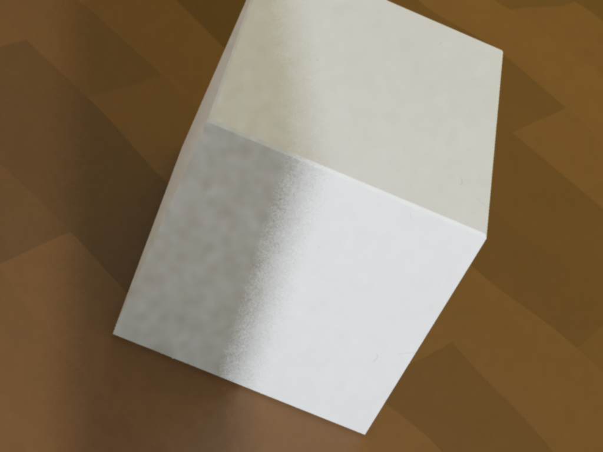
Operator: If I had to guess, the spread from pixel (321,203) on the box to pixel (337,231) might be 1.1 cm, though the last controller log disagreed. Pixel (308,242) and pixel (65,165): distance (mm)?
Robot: 119 mm
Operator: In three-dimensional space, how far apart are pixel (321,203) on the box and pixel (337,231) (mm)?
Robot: 10 mm
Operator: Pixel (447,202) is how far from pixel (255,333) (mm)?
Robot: 73 mm
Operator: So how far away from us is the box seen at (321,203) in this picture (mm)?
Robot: 445 mm
